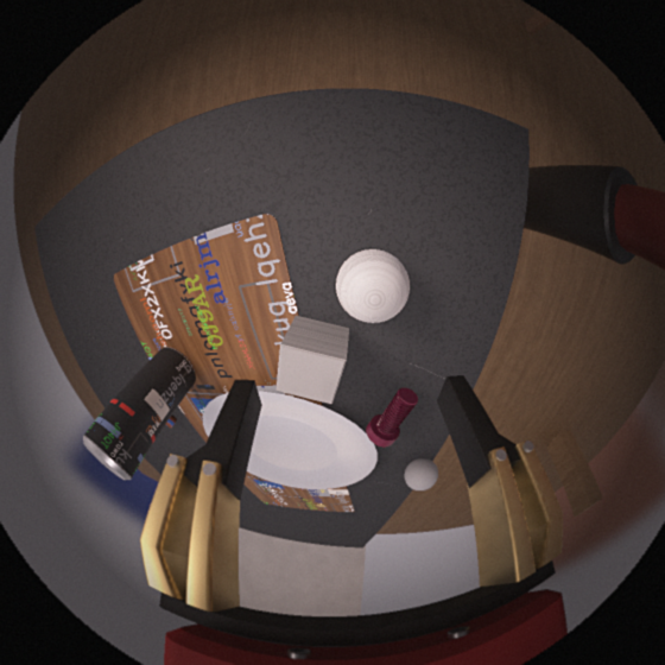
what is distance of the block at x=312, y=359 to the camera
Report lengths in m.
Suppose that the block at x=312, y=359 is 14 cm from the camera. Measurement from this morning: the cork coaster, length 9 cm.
According to the information above, 0.14 metres.
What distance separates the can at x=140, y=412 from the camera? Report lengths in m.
0.138 metres.
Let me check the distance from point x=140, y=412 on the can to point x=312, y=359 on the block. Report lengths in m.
It comes to 0.149 metres.
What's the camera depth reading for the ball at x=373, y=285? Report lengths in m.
Depth: 0.113 metres.
